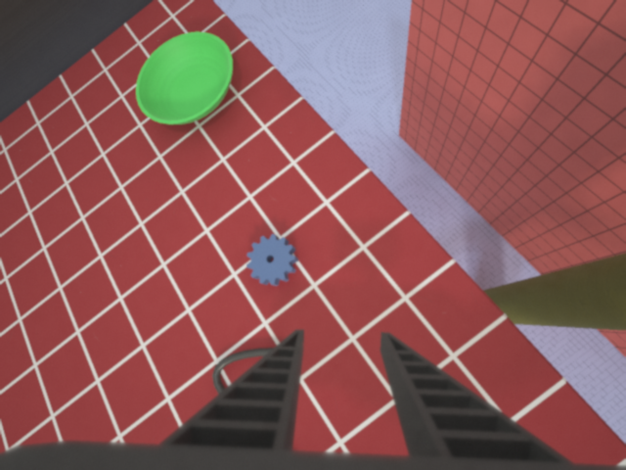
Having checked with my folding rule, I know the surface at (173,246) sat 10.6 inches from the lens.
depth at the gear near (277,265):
9.3 inches
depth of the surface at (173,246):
10.6 inches
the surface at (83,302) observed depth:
10.8 inches
